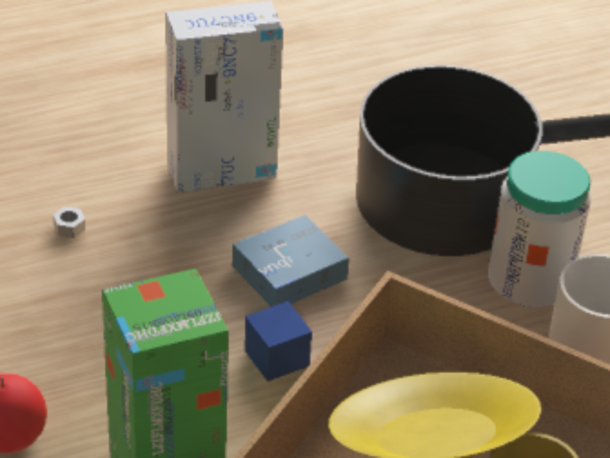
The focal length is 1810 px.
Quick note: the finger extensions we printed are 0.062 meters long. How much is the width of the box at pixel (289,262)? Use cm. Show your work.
Distance: about 163.4 cm
Endpoints: (248, 279), (335, 243)
Span in pixels = sqrt((335 - 248)^2 + (279 - 243)^2) = 94 px
Actual span = distance * span in pixels / focal length = 163.4 * 94 / 1810 = 8.5 cm
